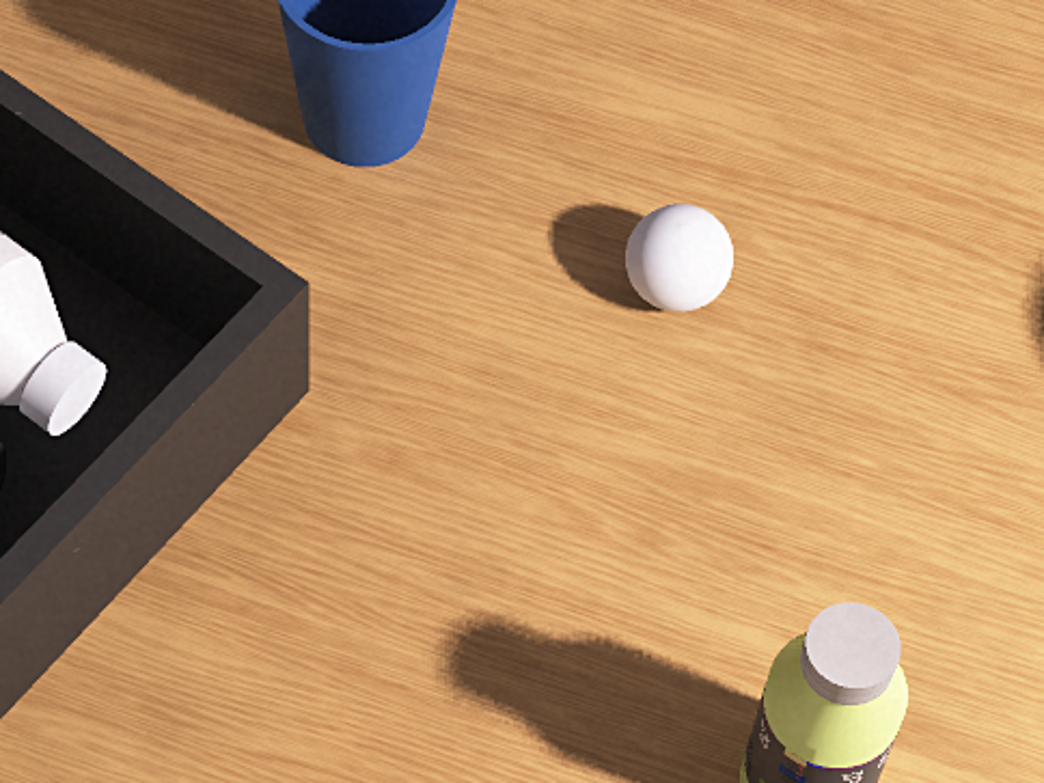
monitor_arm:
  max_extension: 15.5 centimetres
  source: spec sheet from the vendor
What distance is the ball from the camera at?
Measured from the camera, the ball is 114.5 centimetres away.
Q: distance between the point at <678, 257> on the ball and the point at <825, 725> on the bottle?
The point at <678, 257> on the ball and the point at <825, 725> on the bottle are 21.6 centimetres apart.
